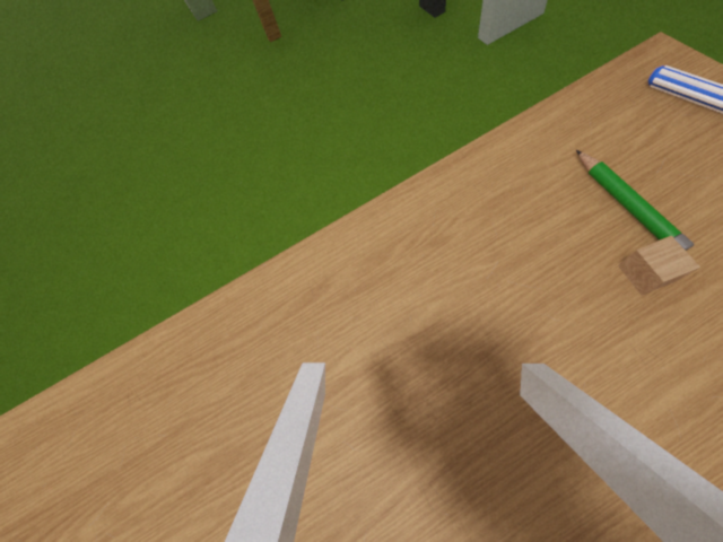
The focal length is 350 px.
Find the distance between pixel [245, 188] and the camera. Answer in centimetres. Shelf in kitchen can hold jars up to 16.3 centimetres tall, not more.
161.9 centimetres
